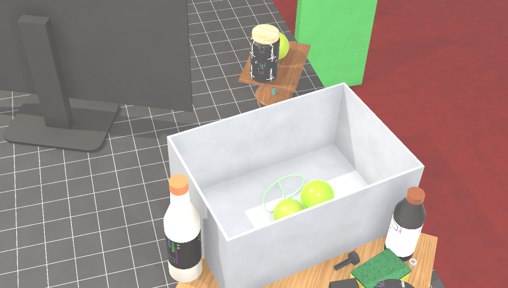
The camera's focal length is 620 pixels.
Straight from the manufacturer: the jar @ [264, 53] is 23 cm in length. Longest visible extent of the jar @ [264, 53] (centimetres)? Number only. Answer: 23
